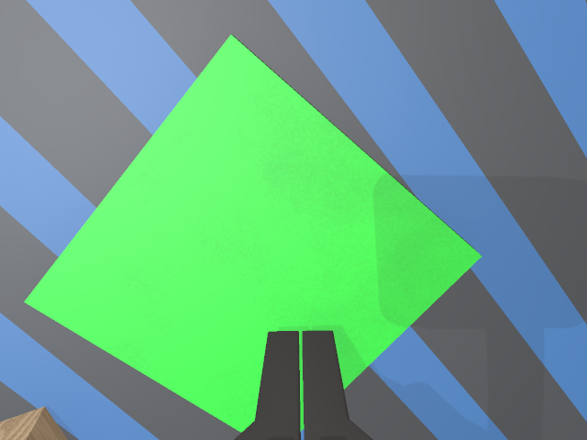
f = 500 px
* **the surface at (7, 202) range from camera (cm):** 14
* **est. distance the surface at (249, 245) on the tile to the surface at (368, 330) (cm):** 4.7
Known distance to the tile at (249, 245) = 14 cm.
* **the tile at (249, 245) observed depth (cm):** 14
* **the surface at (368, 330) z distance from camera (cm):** 15.3
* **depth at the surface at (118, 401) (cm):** 16.5
